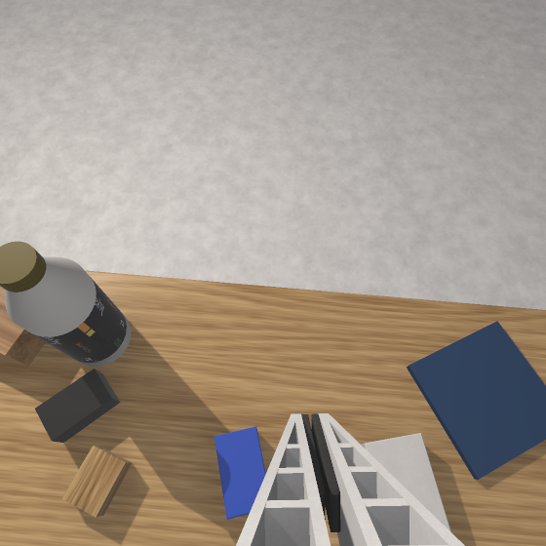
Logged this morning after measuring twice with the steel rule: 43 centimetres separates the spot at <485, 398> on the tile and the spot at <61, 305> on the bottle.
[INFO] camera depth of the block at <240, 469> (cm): 36.2
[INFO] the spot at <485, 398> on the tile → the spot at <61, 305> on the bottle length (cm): 43
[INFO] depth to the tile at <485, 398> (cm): 43.9
